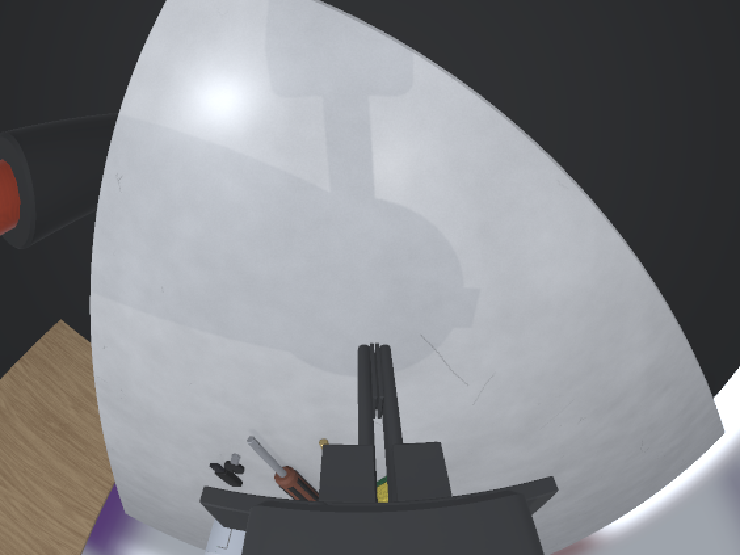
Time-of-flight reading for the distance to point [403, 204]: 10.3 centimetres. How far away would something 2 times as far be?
20.6 centimetres
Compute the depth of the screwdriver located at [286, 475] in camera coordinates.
~17.4 centimetres
